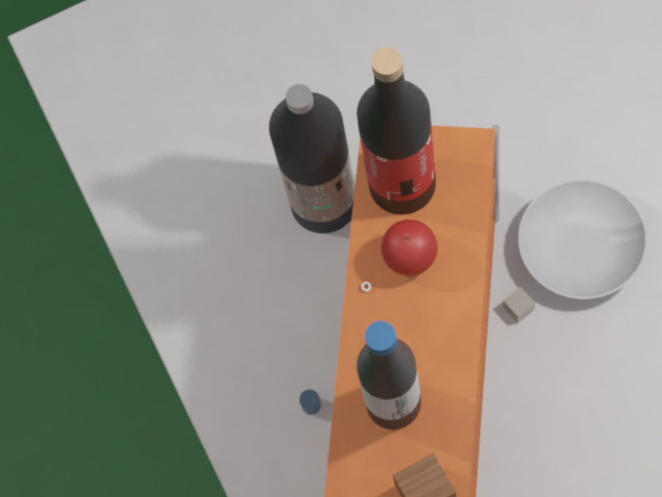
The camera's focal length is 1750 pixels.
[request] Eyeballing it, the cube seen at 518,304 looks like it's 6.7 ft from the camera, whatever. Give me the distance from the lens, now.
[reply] Maybe 7.1 ft.
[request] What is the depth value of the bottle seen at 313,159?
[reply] It's about 6.7 ft away.
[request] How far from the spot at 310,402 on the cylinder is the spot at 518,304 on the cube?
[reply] The distance is about 0.9 ft.
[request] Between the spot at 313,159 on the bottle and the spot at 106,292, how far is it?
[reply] Close to 3.4 ft.
